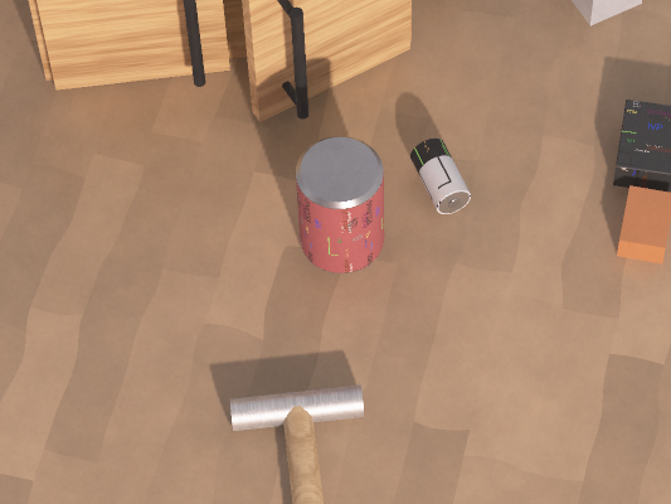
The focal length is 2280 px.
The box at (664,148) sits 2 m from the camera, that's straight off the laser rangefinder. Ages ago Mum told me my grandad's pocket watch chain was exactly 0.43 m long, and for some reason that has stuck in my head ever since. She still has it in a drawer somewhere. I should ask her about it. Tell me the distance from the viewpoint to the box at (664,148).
2 m
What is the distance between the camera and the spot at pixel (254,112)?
2.06 m
